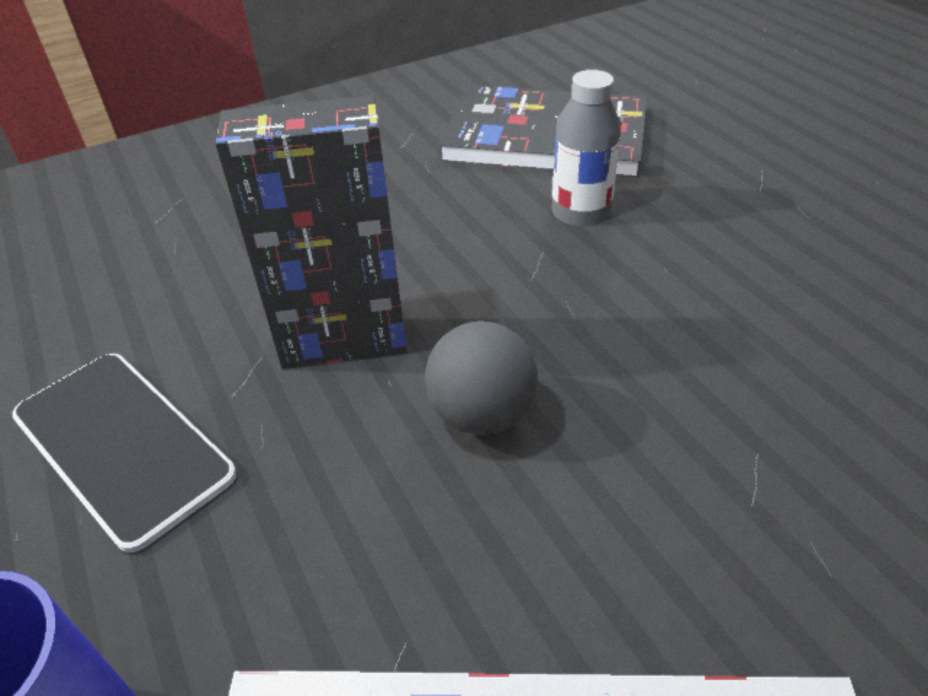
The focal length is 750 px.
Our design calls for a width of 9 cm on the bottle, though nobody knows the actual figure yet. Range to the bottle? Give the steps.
True size ≈ 4.9 cm
Opposite edges: (556, 145), (618, 151)
Size in the image = √((618 - 556)² + (151 - 145)²) = 62 px
Depth = focal length × true size / size in the image = 750 × 4.9 / 62 = 59.3 cm
